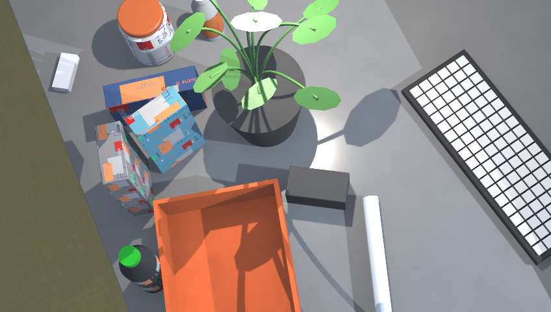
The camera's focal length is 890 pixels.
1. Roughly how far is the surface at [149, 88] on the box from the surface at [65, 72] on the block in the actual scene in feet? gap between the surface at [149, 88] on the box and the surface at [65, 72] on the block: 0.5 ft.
0.5 ft
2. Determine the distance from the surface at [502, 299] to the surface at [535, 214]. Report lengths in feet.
0.4 ft
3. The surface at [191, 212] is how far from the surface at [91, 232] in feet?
Straight line: 2.5 ft.
